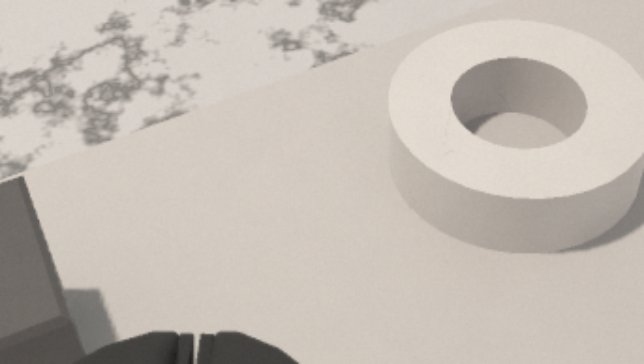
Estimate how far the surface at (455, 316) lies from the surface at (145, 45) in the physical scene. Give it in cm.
12.9 cm
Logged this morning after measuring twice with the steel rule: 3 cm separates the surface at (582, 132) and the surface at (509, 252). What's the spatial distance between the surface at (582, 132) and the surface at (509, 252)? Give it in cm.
3 cm
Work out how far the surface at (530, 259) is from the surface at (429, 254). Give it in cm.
2.1 cm
